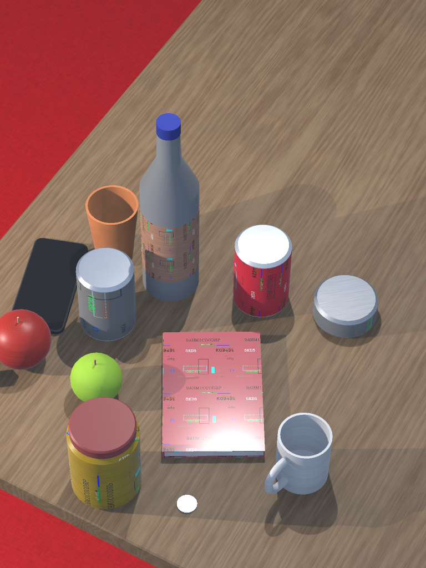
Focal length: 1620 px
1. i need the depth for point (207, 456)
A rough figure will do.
202 centimetres
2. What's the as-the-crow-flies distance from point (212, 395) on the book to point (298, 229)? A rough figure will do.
31 centimetres
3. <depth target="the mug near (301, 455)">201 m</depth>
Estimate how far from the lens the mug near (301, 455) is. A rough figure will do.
I think there's been a mix-up: it looks like 201 centimetres, not 201 m.
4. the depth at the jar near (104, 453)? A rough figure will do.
187 centimetres
